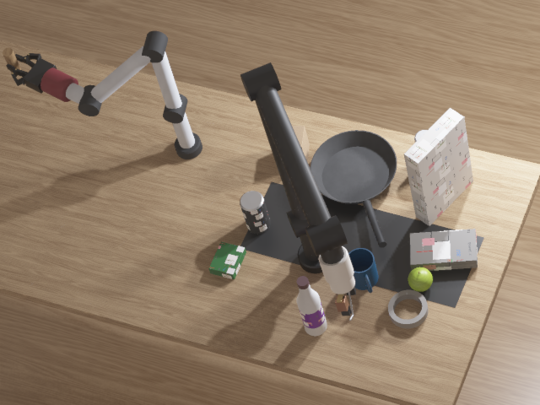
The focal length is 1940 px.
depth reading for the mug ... 5.16 m
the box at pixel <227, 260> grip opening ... 0.08 m
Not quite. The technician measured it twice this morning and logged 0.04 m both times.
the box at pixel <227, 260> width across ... 0.04 m
